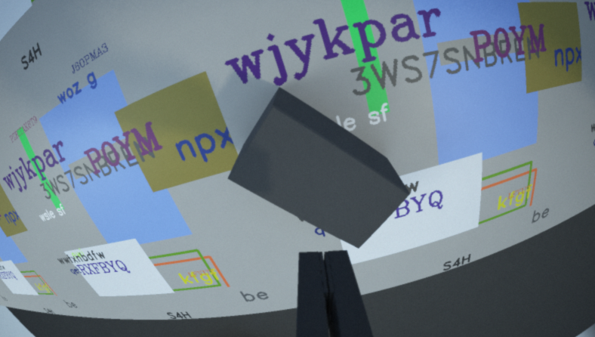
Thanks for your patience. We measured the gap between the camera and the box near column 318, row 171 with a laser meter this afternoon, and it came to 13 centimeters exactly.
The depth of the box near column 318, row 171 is 13 centimeters.
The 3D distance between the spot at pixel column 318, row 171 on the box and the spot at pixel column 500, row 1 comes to 15.9 centimeters.
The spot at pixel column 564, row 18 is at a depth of 12.5 centimeters.
